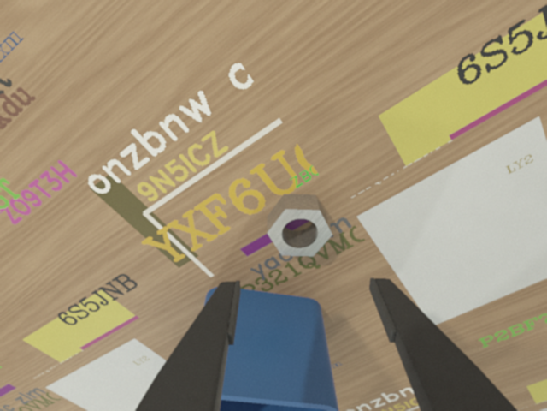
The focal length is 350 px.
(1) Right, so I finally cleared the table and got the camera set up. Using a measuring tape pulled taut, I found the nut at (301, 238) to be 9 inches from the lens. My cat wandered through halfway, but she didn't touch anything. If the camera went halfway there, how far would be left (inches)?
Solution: 4.5 inches
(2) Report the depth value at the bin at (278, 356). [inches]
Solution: approximately 8.7 inches
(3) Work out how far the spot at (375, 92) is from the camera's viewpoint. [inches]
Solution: approximately 7.4 inches
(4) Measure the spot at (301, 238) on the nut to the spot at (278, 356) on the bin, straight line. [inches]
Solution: approximately 2.9 inches
